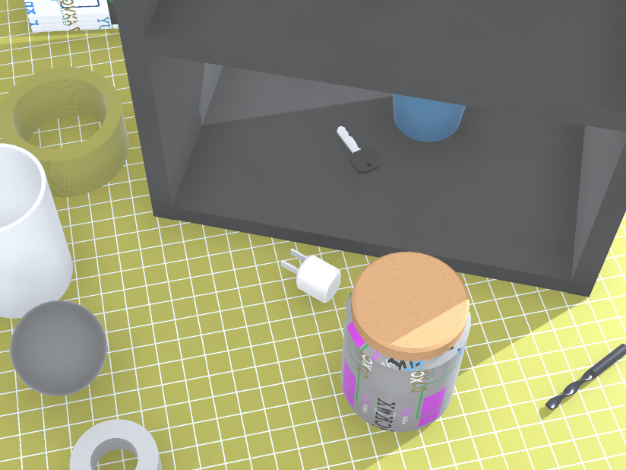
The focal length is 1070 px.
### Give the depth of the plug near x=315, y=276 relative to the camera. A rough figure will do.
Approximately 31 inches

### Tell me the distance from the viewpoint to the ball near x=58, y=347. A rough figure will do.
Approximately 28 inches

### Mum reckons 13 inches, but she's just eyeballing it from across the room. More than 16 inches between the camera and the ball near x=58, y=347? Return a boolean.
True

